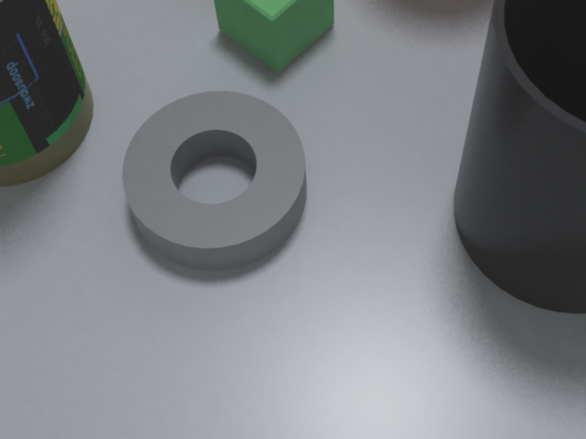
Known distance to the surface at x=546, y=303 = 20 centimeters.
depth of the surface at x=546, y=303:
20 centimeters
